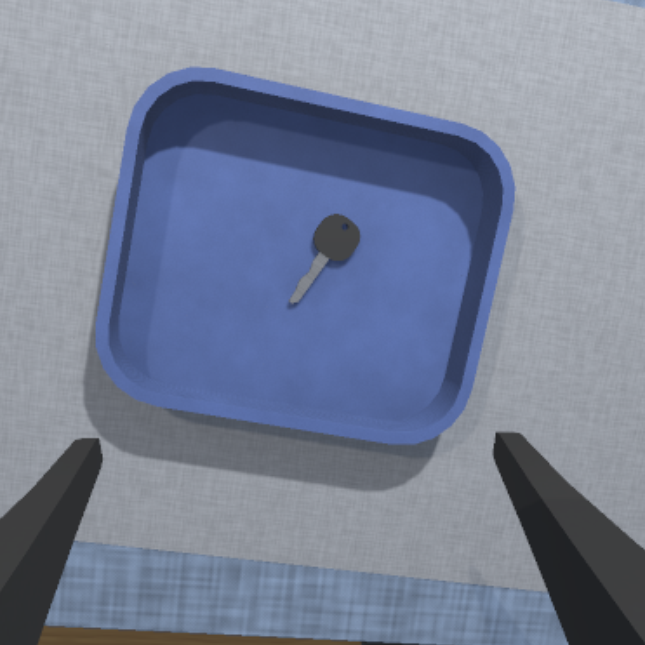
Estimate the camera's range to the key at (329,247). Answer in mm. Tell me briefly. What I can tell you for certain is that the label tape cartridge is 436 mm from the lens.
About 326 mm from the camera.

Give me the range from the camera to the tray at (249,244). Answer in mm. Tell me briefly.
Depth: 323 mm.

